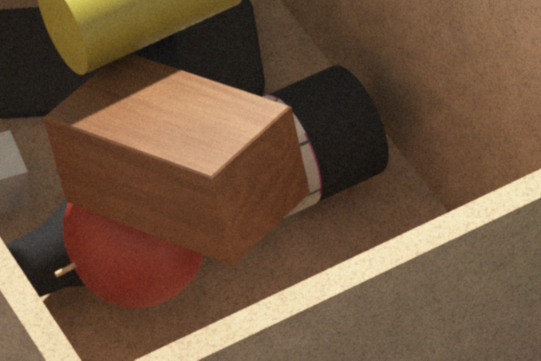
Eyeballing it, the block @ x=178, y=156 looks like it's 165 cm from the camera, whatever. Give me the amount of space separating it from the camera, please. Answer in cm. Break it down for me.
True size ~ 7.4 cm
Endpoints: (147, 232), (205, 79)
Apparent size = sqrt((205 - 147)**2 + (232 - 79)**2) = 164 px
Focal length ~ 2820 px
Depth = focal length * true size / apparent size = 2820 * 7.4 / 164 = 127.2 cm
